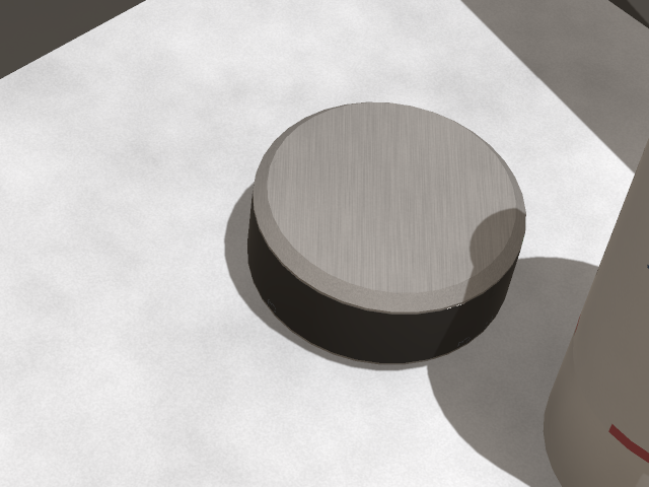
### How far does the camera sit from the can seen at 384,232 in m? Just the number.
0.462

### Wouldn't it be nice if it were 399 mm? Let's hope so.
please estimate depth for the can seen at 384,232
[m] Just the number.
0.462

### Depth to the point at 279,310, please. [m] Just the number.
0.473

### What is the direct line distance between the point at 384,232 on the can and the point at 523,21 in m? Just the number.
0.154

